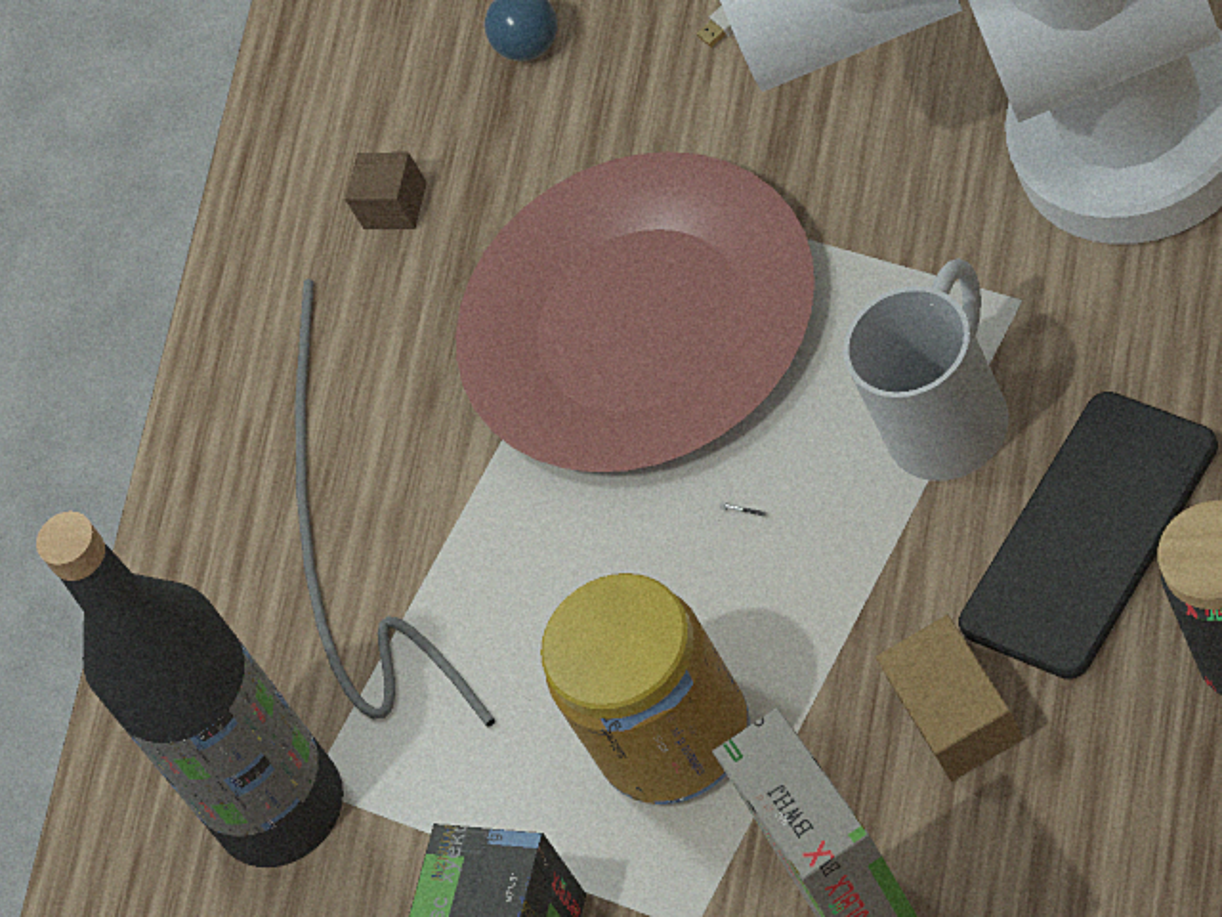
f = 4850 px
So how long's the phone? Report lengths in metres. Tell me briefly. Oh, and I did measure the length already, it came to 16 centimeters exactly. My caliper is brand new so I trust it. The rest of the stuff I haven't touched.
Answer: 0.16 metres, going by the figure you gave.
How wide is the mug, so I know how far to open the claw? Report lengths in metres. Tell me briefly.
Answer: 0.07 metres
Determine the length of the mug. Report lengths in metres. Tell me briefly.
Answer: 0.11 metres.
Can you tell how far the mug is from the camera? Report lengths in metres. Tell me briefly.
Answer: It's 2.66 metres away.
